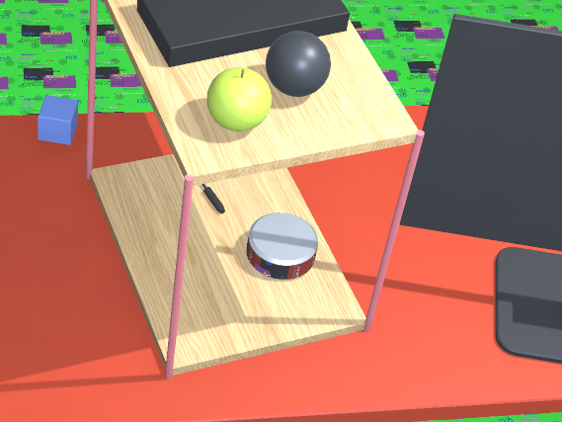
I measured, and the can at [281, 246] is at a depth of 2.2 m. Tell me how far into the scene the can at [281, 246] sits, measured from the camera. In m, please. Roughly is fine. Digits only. 2.2
